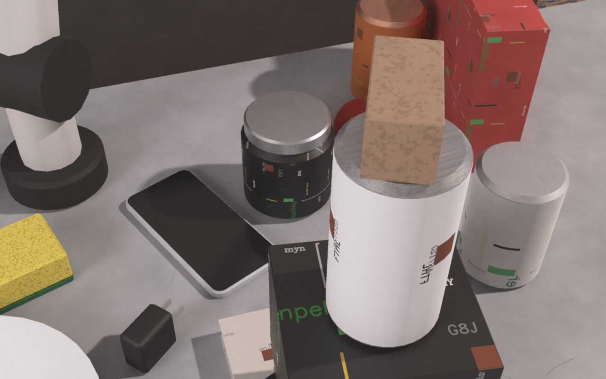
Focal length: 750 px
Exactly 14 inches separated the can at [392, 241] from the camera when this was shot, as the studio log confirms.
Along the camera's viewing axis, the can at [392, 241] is 14 inches out.
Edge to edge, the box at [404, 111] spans 1.3 inches.
